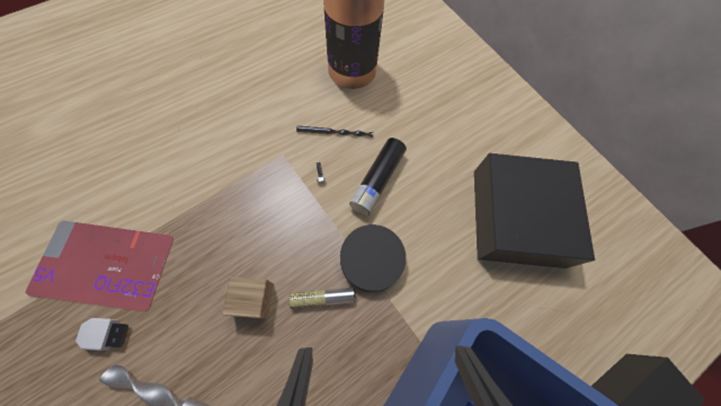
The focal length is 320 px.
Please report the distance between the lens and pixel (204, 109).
11.2 inches
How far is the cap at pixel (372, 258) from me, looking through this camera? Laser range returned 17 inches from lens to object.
17 inches
